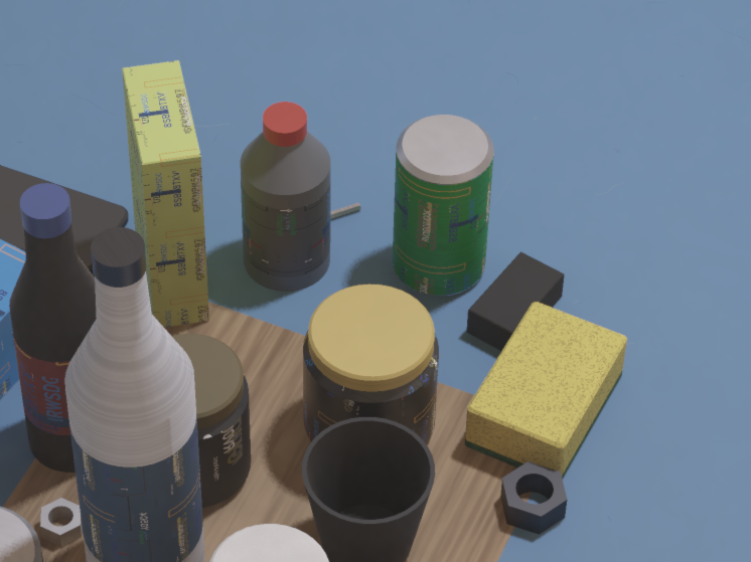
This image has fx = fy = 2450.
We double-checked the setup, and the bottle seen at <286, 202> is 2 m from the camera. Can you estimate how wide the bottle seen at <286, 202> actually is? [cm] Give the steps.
Distance from the camera = 200.0 cm (given)
Edges: (242, 196), (330, 196)
Size in pixels = 330 - 242 = 88 px
Physical size = distance from the camera * size in pixels / focal length = 200.0 * 88 / 2450 = 7.2 cm
